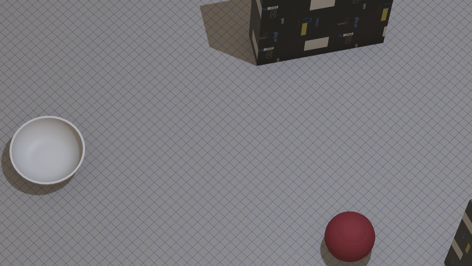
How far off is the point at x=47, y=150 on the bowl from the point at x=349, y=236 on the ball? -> ~0.44 m.
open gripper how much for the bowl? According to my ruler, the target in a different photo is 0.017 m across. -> ~0.1 m.
